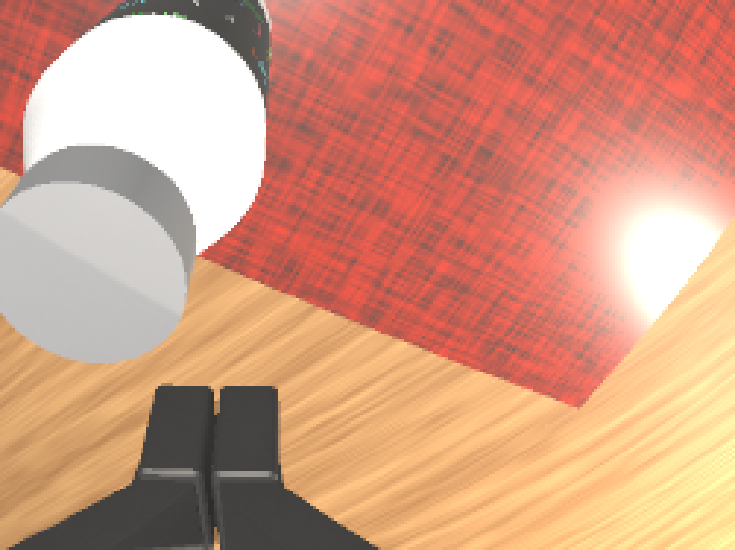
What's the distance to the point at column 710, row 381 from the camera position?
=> 0.341 meters.
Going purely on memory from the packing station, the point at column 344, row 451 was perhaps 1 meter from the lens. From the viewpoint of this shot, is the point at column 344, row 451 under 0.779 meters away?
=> Yes.
